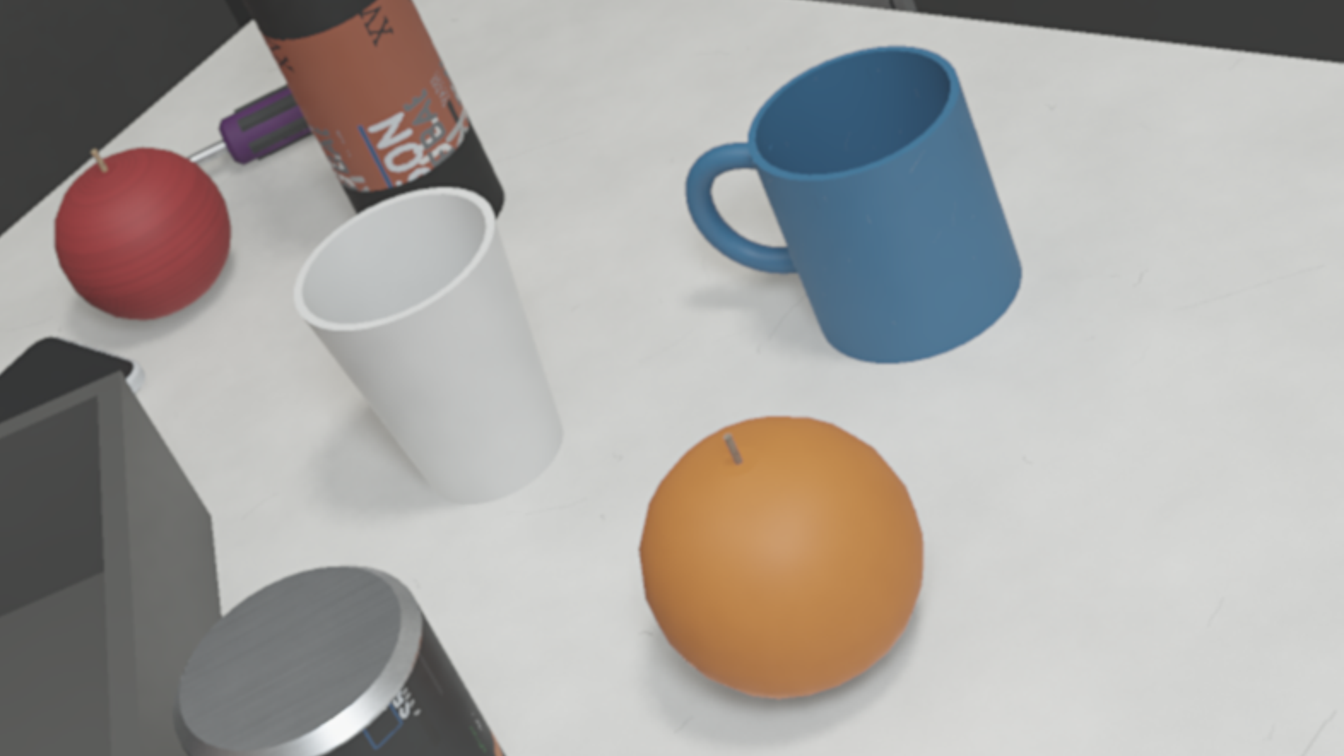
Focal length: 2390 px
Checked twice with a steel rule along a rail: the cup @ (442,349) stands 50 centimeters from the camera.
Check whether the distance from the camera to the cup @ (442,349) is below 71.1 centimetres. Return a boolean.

True

